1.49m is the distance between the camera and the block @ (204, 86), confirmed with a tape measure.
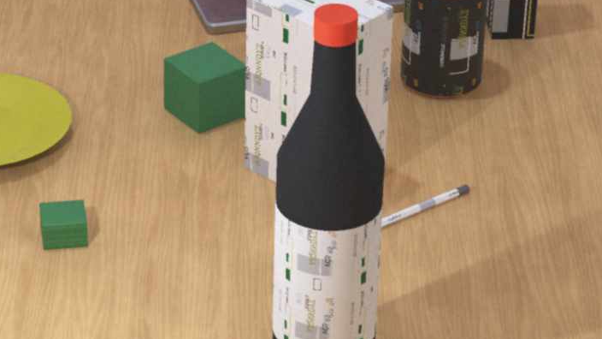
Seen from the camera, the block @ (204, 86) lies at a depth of 1.49m.
